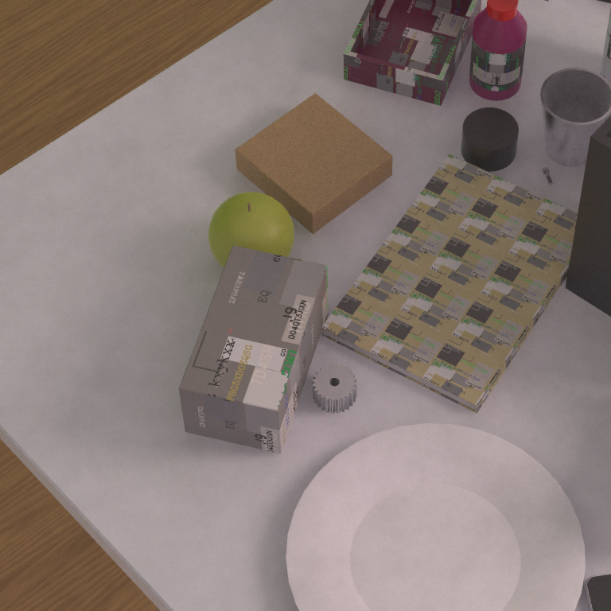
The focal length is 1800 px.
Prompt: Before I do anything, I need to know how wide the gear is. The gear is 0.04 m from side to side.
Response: 0.04 m

